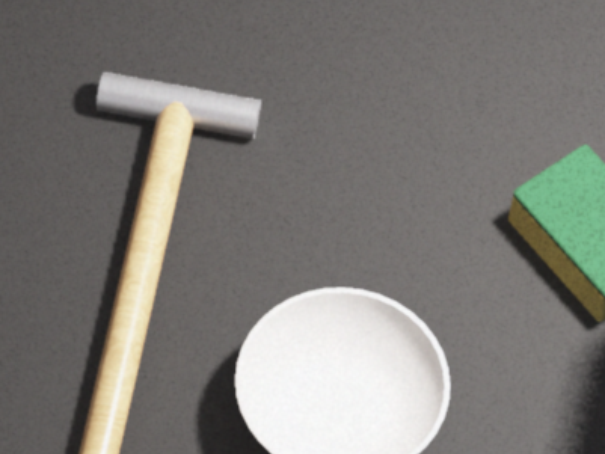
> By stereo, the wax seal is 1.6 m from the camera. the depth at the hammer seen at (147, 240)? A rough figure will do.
Somewhere near 2.3 m.
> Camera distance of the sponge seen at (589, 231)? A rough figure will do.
Roughly 2.3 m.
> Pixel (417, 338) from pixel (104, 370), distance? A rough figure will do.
roughly 0.2 m
